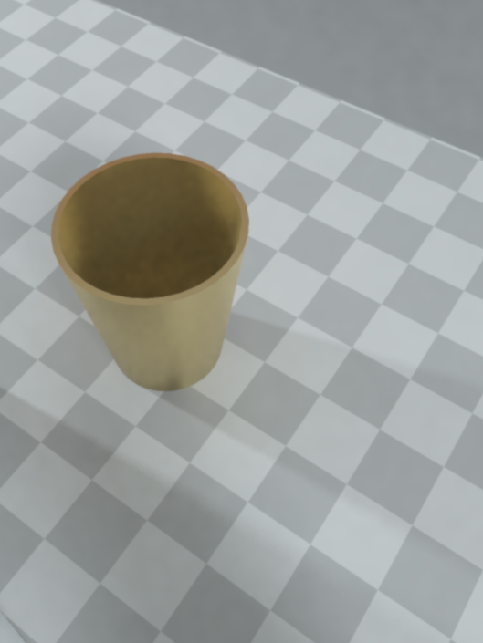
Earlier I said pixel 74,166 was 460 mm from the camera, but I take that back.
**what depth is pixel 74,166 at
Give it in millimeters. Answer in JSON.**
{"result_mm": 445}

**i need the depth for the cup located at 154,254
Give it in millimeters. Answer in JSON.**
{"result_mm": 361}

